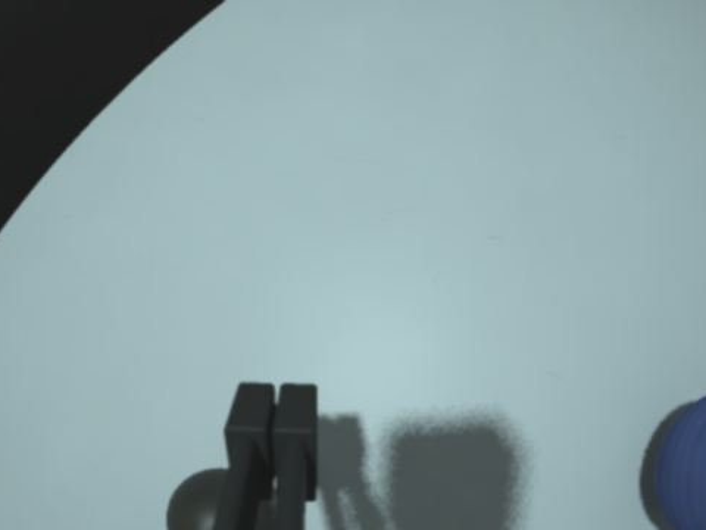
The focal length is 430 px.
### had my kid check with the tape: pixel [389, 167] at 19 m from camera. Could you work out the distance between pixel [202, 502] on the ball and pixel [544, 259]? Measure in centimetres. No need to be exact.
Roughly 16 cm.

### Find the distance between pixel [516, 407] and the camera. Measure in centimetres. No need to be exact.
Roughly 15 cm.

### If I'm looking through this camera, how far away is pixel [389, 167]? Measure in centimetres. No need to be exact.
19 m can't be right. It looks like about 19 cm.

